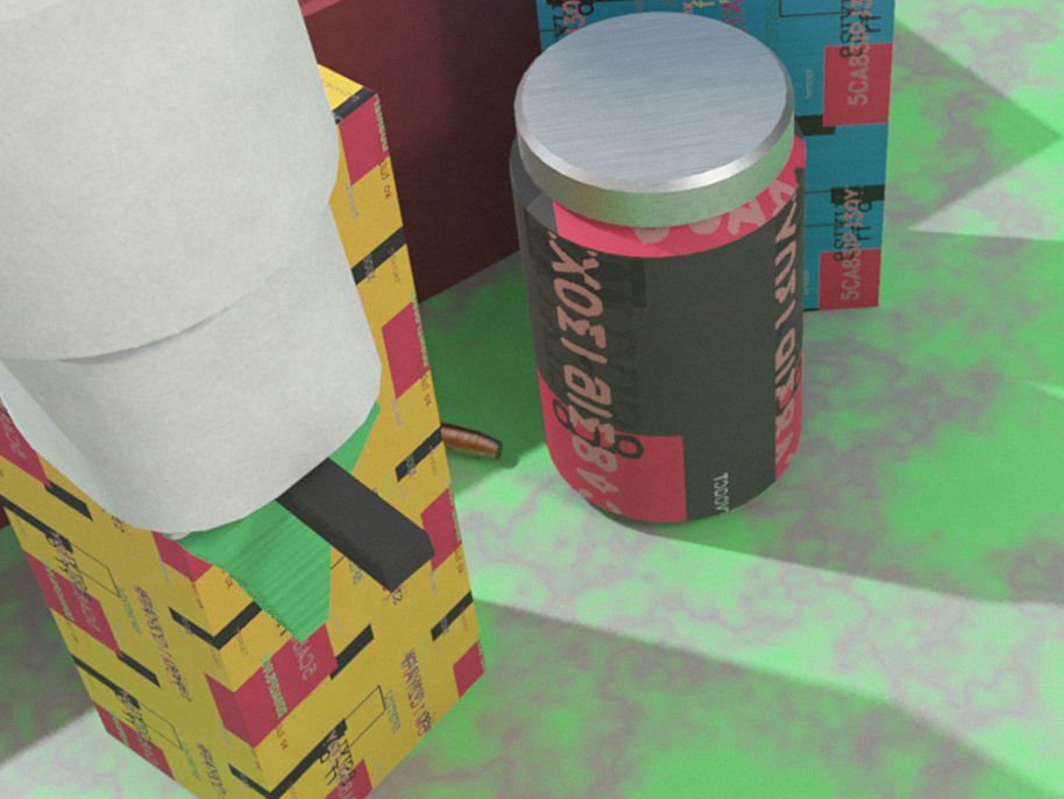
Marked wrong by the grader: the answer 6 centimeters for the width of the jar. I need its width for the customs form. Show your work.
Depth ≈ 51.4 cm
Edge pixels: (523, 266), (803, 266)
Apparent size = 803 - 523 = 280 px
Focal length ≈ 1990 px
Physical size = depth * apparent size / focal length = 51.4 * 280 / 1990 = 7.2 cm
